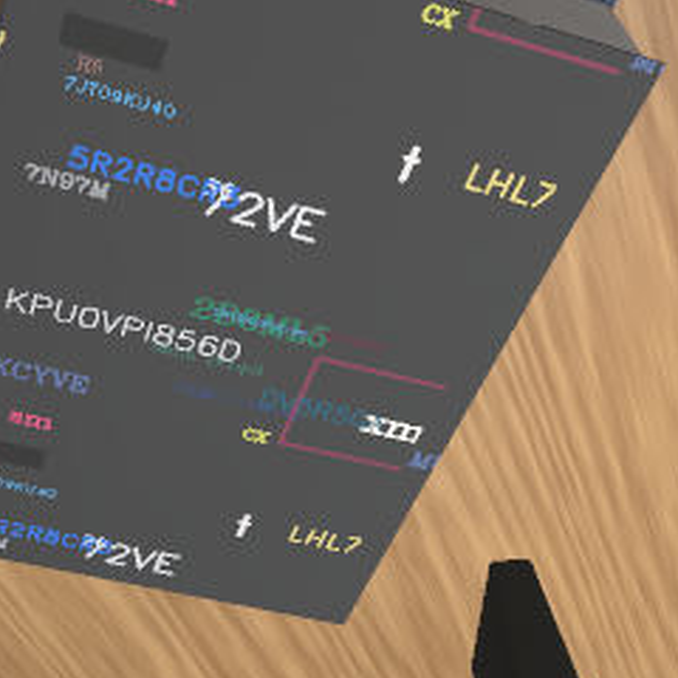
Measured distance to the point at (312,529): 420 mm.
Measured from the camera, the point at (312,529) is 420 mm away.
